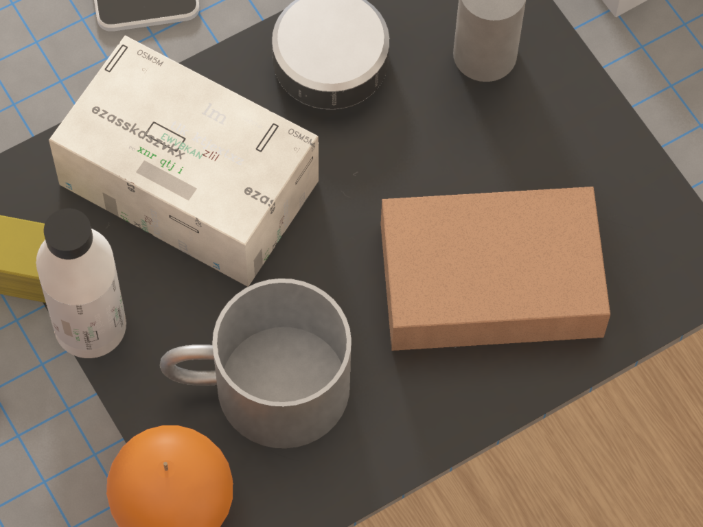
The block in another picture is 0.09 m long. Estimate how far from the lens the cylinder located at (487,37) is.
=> 1.58 m
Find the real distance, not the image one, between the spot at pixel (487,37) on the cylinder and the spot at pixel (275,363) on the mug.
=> 0.28 m
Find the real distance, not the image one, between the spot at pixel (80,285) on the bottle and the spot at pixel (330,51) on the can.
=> 0.28 m
